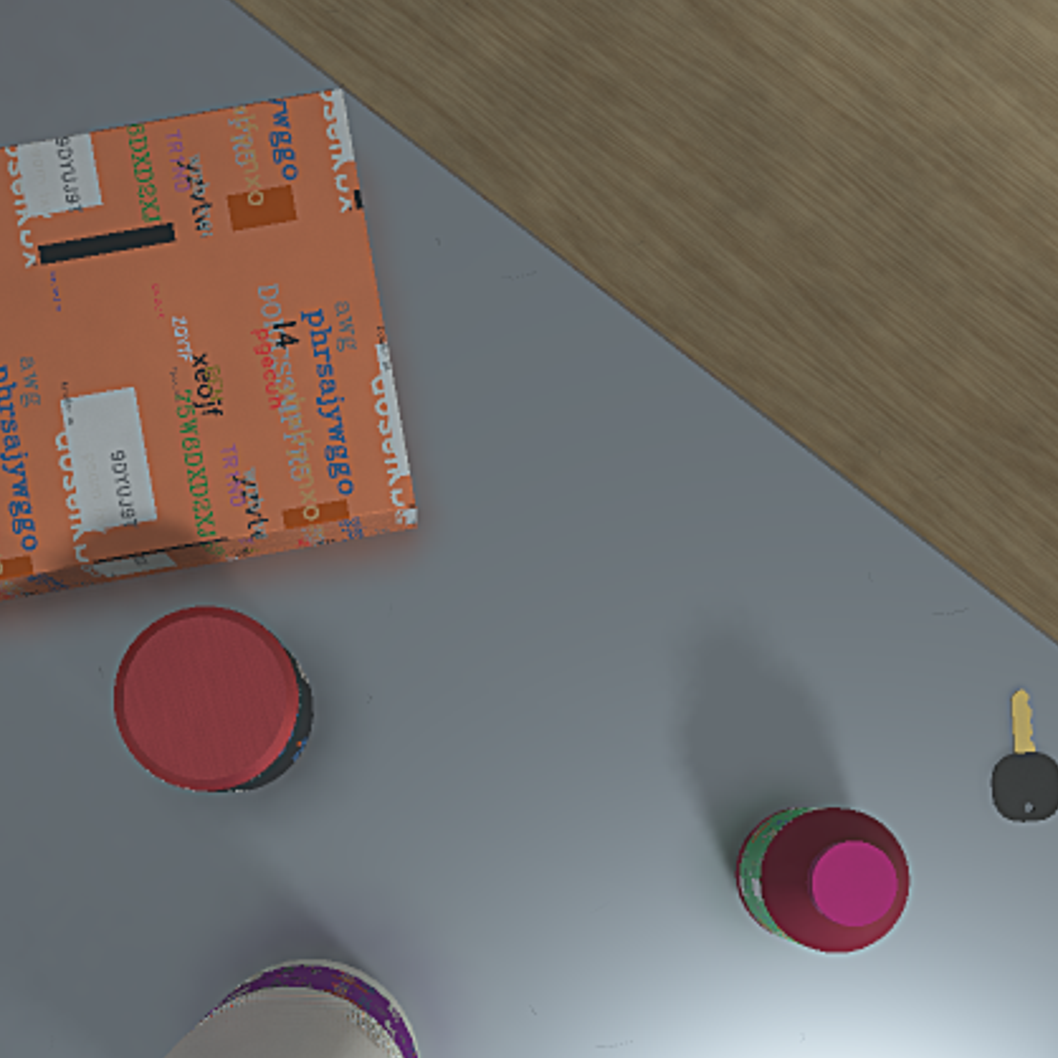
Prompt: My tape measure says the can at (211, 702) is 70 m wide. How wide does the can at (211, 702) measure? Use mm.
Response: About 70 mm, going by the photo. Is 70 m a typo?

